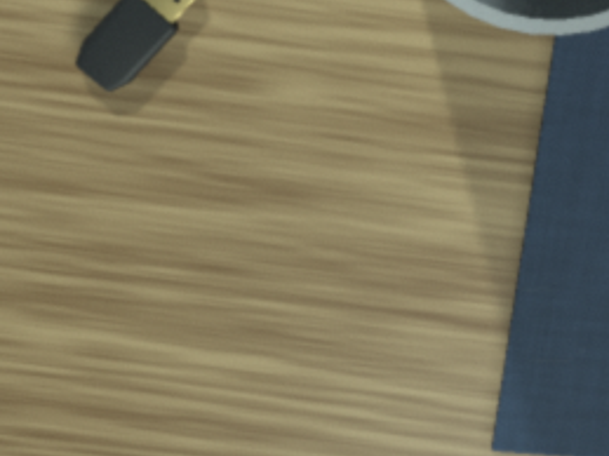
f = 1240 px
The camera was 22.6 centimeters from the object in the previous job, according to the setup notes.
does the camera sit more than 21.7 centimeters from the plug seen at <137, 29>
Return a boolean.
True

